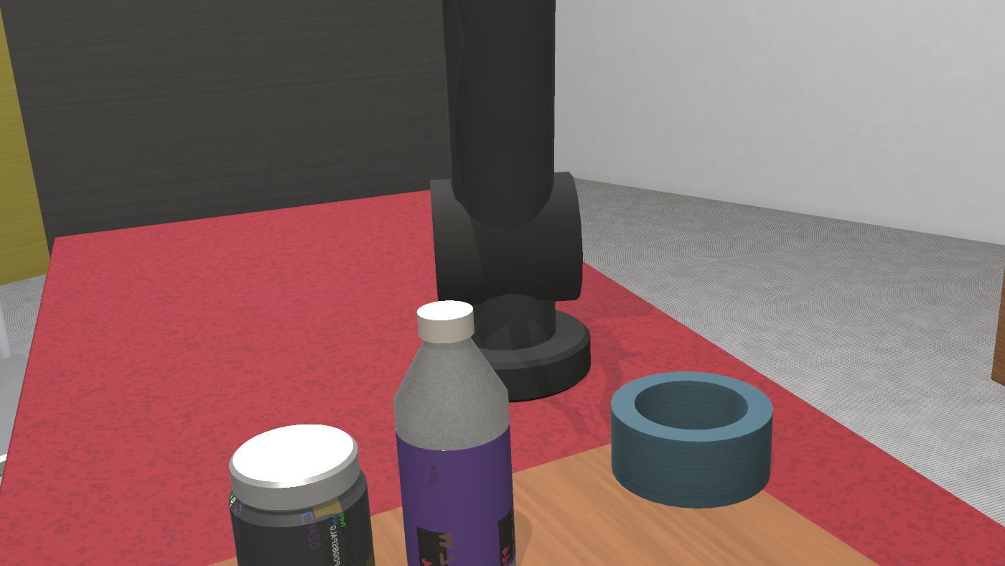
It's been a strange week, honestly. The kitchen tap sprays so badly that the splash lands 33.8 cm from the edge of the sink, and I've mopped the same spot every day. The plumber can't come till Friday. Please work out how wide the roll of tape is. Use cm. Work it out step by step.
Distance from the camera ≈ 65.4 cm
Edge pixels: (611, 439), (771, 439)
Span in pixels = 771 - 611 = 160 px
Focal length ≈ 990 px
True span = distance from the camera · span in pixels / focal length = 65.4 · 160 / 990 = 10.6 cm
